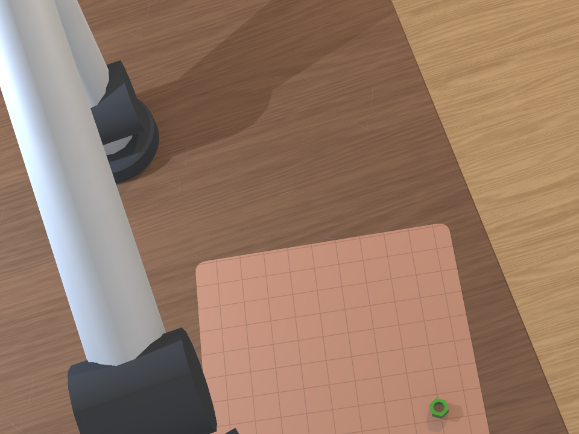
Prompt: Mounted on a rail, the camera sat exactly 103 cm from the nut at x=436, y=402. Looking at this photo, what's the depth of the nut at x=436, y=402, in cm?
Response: 103 centimetres

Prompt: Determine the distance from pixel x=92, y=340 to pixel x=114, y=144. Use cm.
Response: around 42.4 centimetres

